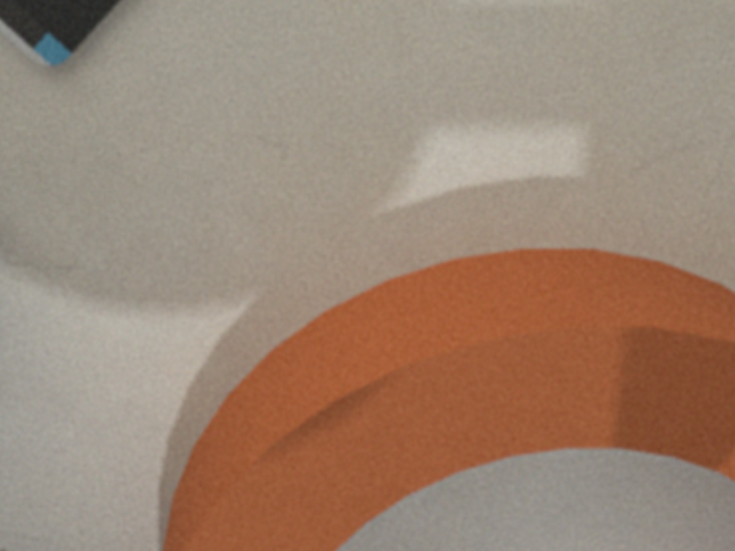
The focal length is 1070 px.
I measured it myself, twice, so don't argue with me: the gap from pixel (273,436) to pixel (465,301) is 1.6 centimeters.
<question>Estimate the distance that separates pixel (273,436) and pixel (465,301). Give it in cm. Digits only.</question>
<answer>1.6</answer>
